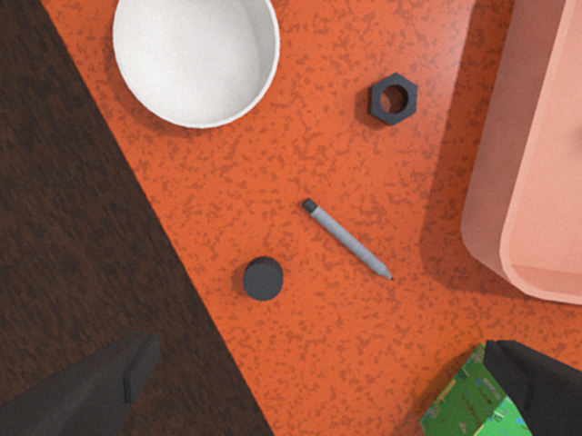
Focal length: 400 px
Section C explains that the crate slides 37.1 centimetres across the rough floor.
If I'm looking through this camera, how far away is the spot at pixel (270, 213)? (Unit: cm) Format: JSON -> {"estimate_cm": 38.5}
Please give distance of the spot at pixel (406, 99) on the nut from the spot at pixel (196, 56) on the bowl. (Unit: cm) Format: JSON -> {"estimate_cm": 18.7}
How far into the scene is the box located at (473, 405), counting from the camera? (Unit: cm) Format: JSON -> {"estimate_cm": 37.7}
